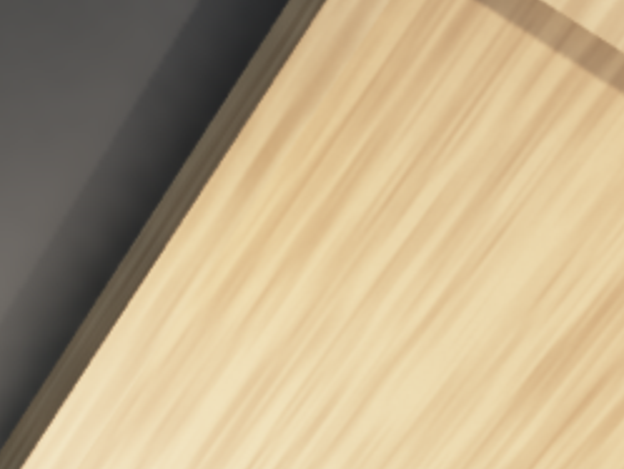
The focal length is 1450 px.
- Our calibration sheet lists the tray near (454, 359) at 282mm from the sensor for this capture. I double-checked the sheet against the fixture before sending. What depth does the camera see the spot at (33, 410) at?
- 275mm.
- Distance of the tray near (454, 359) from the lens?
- 282mm.
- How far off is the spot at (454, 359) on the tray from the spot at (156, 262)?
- 69mm.
